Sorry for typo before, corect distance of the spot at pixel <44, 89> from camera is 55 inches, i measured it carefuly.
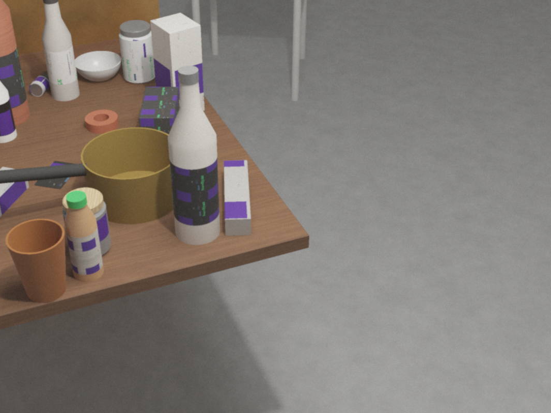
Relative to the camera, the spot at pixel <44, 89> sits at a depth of 55 inches.
